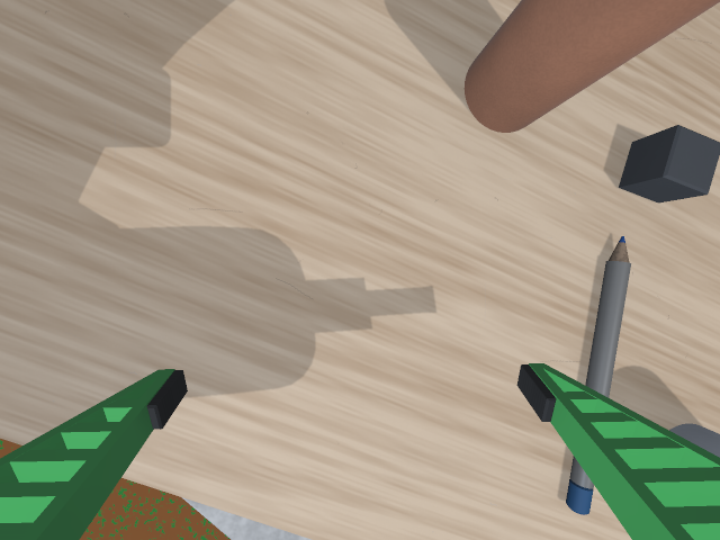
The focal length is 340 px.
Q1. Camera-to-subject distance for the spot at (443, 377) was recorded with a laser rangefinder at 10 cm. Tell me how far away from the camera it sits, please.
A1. 10 cm

